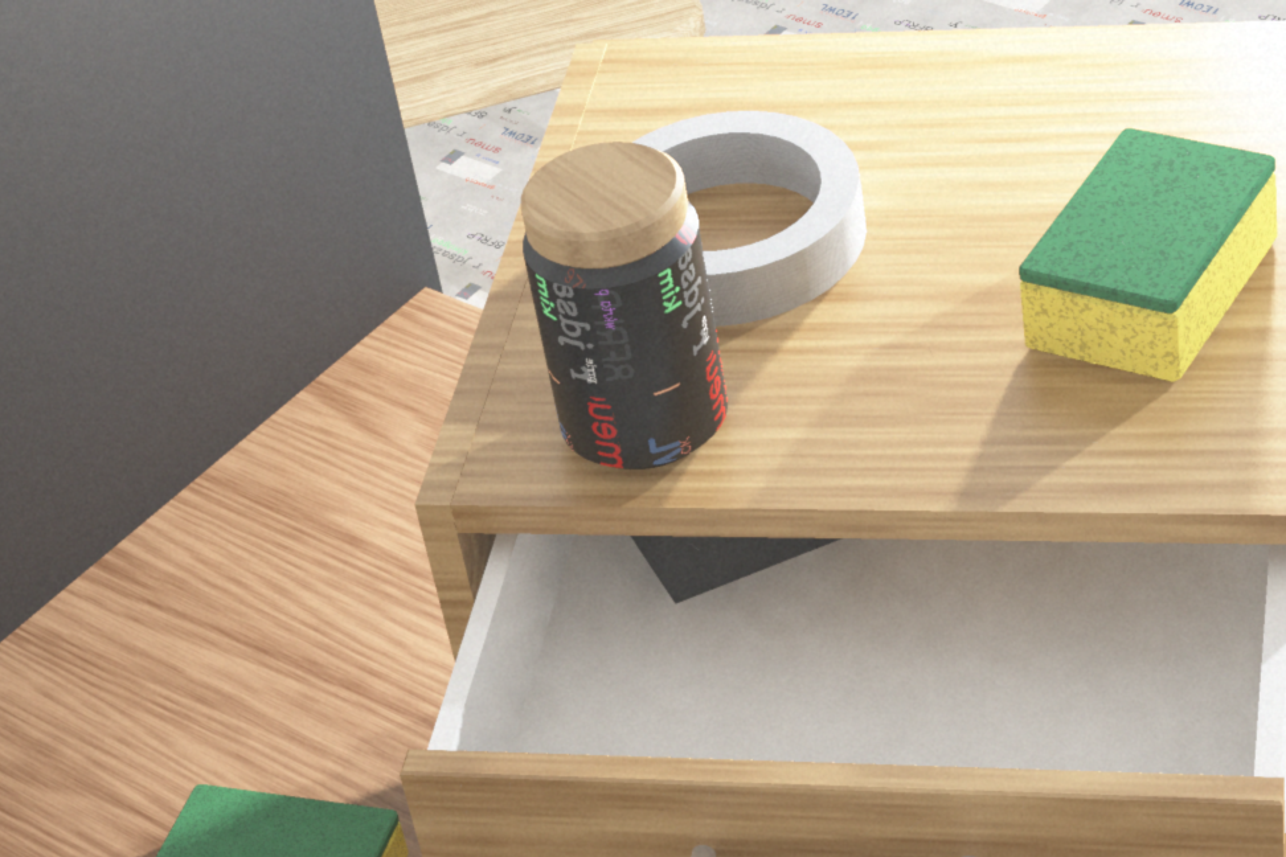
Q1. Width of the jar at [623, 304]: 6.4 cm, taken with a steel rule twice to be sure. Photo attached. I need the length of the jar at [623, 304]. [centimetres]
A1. 12.4 cm.

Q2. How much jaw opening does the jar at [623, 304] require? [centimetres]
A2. From what you told me, 6.4 cm.

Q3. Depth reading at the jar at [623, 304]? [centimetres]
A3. The depth is 117.9 cm.

